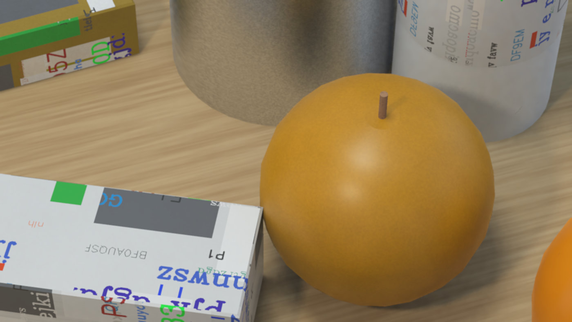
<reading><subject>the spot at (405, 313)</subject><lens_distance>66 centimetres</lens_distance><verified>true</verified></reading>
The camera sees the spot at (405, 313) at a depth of 66 centimetres.
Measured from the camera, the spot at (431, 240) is 61 centimetres away.
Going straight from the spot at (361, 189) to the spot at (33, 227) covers 13 centimetres.
